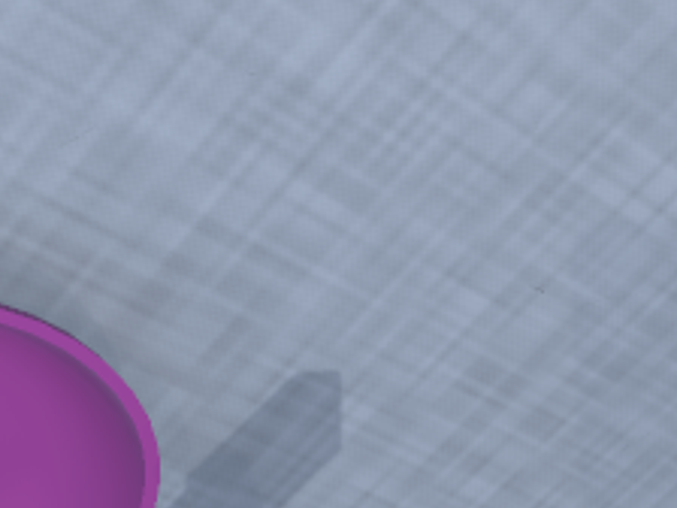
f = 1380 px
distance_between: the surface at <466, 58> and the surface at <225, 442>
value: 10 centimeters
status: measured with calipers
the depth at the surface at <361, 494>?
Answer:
31.1 centimeters
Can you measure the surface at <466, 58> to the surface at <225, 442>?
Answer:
10 centimeters
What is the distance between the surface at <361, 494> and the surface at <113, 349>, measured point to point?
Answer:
7.1 centimeters
